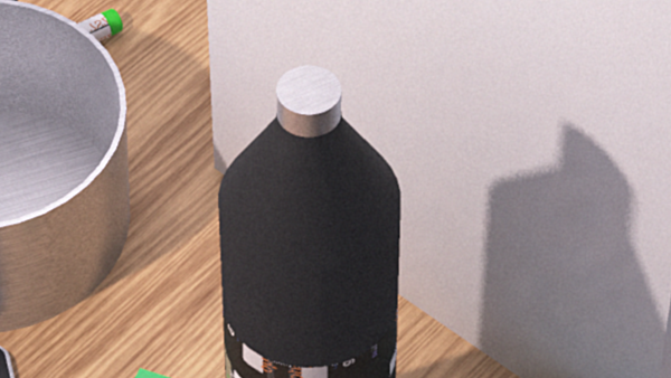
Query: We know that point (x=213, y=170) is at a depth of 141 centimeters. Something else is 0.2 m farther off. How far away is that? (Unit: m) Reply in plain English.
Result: Going by the figure you gave, it's 1.61 m.
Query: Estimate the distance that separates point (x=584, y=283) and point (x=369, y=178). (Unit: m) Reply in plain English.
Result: The straight-line distance between point (x=584, y=283) and point (x=369, y=178) is 0.15 m.
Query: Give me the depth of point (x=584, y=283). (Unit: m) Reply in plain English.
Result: Point (x=584, y=283) has a depth from the camera of 1.26 m.
